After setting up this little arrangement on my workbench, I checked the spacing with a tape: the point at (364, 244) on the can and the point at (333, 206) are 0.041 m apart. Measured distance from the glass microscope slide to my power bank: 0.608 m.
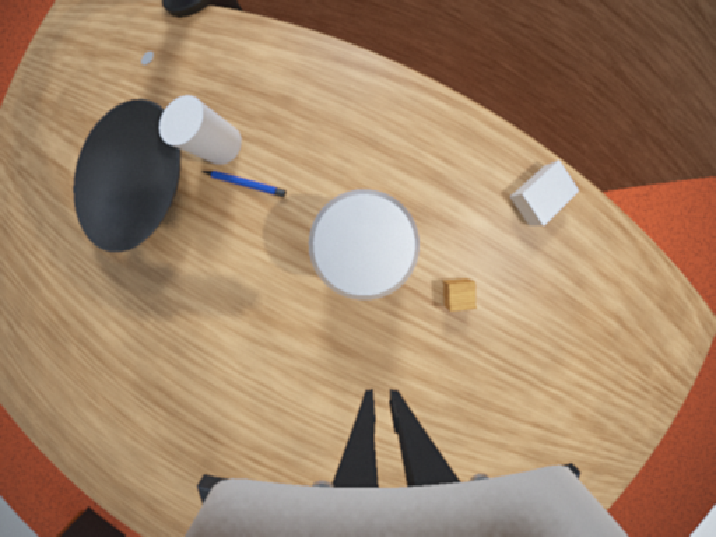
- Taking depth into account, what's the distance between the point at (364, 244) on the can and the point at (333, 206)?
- 0.041 m
